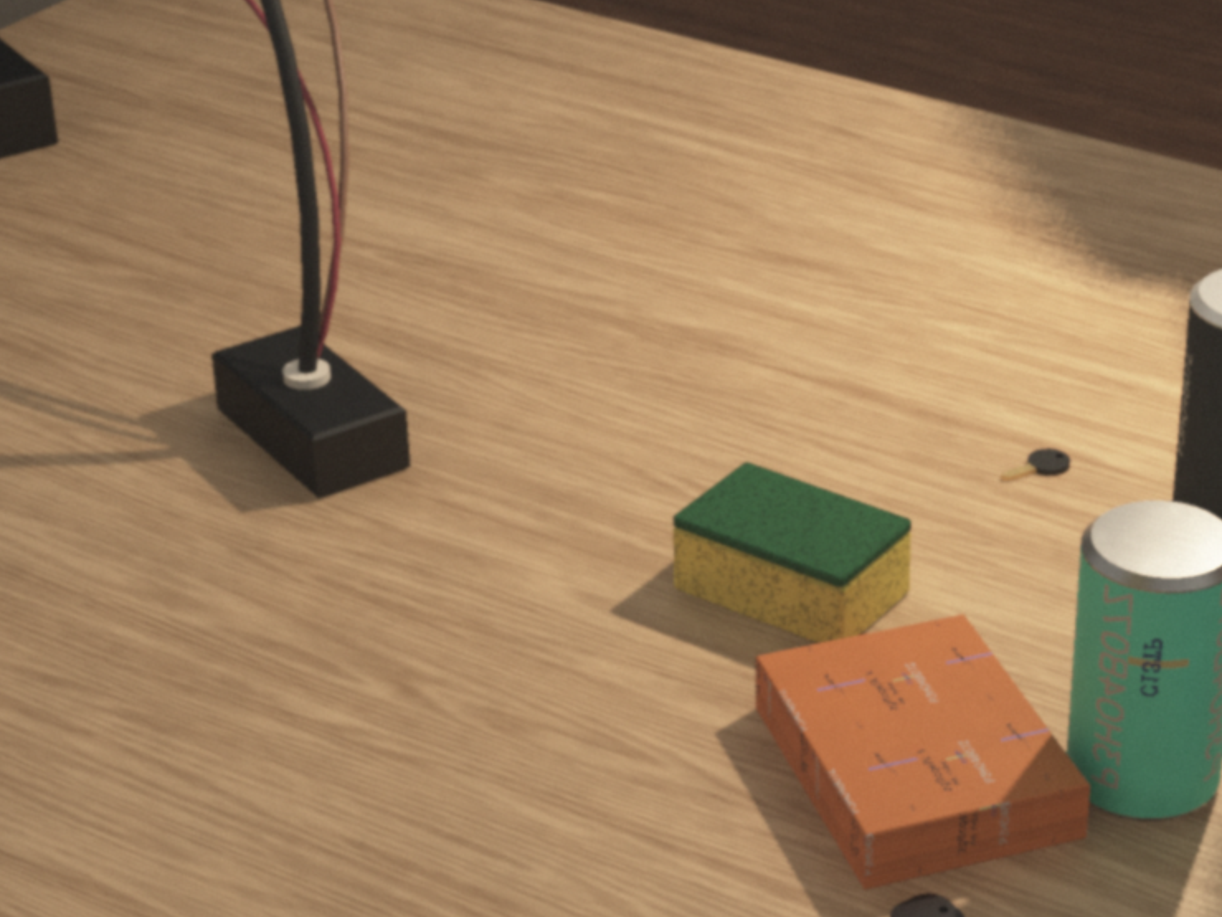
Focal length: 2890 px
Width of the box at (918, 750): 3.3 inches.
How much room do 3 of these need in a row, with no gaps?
9.9 inches.
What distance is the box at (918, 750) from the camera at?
Around 37.4 inches.
